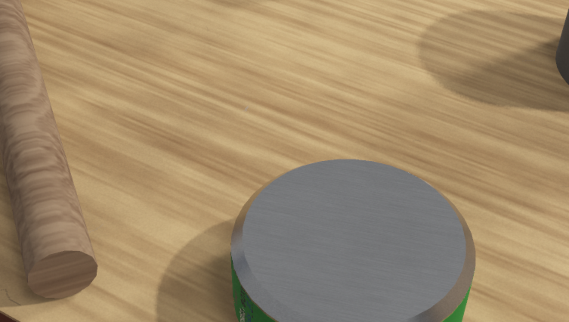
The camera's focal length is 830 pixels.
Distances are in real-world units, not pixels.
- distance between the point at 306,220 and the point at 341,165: 31mm
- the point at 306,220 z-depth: 291mm
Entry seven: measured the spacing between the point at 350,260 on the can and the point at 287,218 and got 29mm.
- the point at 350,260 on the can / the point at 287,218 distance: 29mm
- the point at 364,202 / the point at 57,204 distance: 115mm
